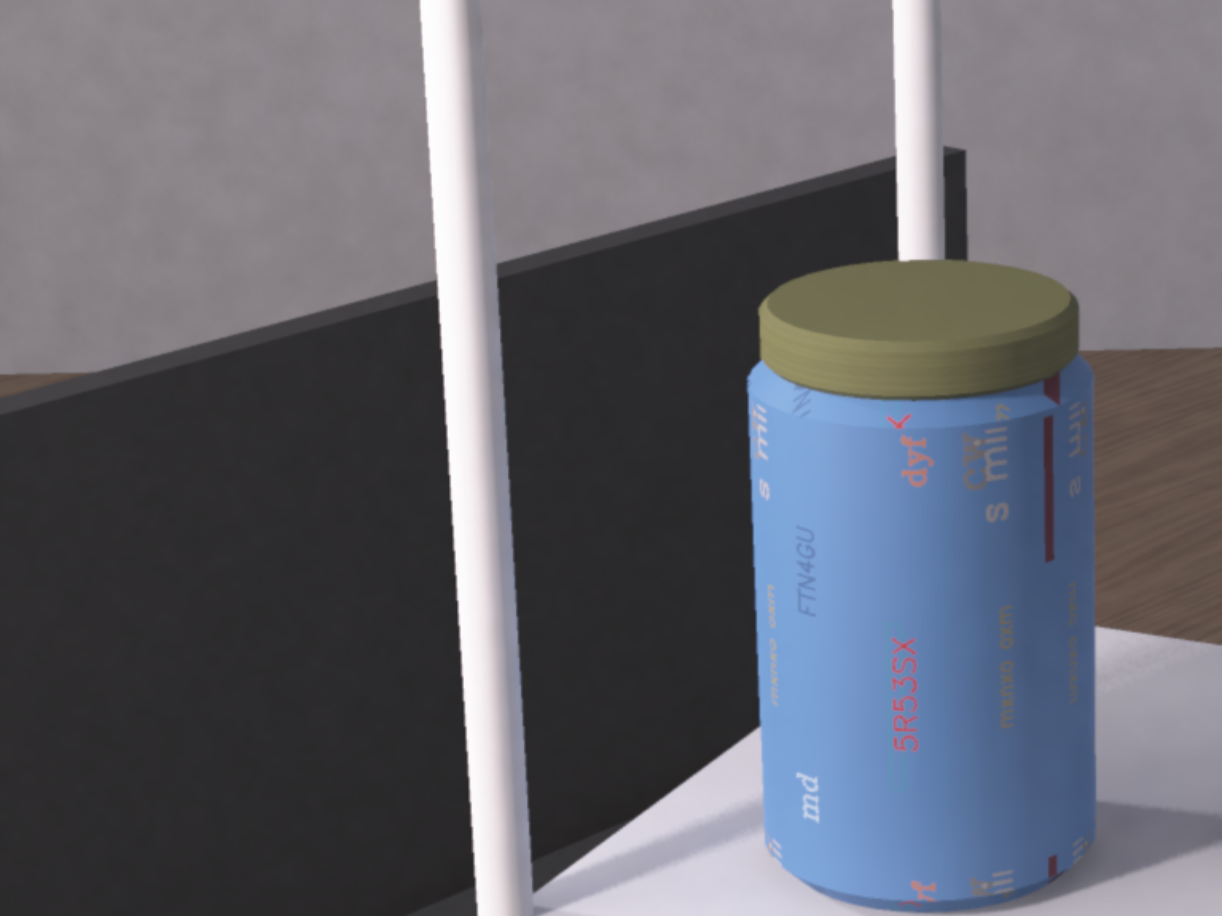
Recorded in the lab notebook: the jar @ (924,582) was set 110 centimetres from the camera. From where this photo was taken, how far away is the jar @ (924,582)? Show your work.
Distance: about 110.0 cm (your figure)
So the depth is 110.0 cm.
